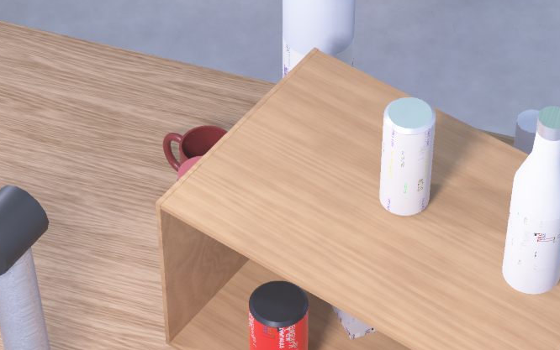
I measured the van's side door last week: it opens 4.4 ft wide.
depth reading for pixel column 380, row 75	11.9 ft
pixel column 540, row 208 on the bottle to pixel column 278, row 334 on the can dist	1.2 ft
